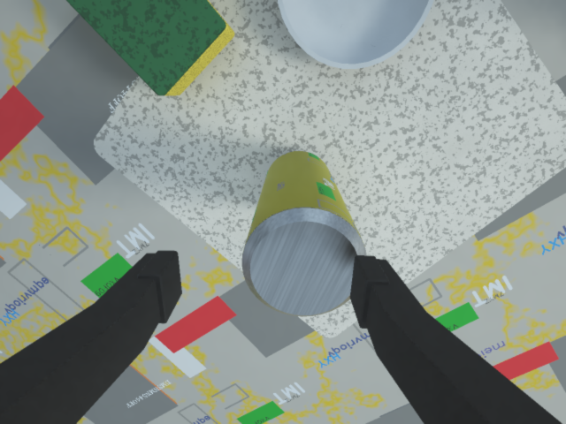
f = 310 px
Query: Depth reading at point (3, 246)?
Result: 11 in
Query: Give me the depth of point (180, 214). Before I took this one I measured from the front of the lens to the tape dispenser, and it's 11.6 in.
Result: 10.4 in
